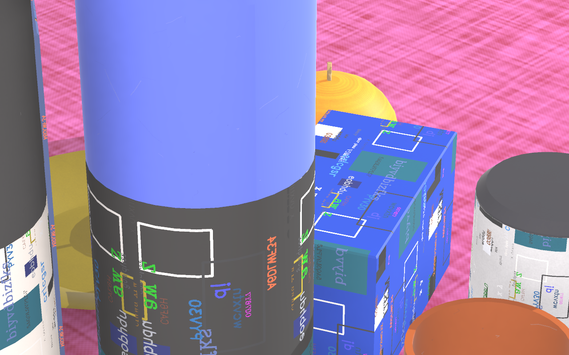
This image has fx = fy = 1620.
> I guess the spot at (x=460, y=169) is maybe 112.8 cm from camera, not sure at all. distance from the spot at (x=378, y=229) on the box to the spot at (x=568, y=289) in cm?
The distance is about 10.1 cm.
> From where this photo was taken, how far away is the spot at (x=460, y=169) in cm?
I'd estimate 92.8 cm.
